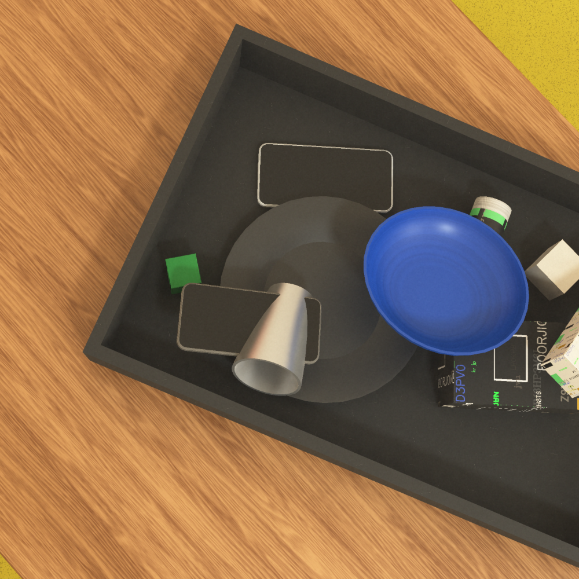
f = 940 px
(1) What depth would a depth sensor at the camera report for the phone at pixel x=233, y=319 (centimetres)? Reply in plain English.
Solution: 99.1 cm, roughly.
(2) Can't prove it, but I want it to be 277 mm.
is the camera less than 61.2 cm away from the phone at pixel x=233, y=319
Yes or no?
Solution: no
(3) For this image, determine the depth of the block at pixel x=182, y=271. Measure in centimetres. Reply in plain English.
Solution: Looks like 102.9 cm.
